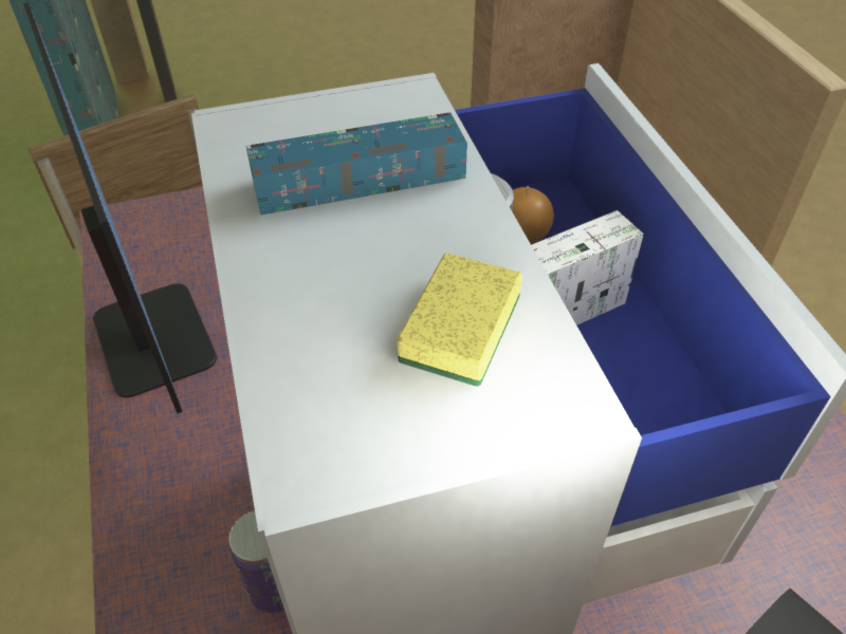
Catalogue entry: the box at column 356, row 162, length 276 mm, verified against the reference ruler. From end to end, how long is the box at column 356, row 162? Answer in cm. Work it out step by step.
Physical size ≈ 27.6 cm (from the question)
No estimate is needed, so the answer is 27.6 cm.
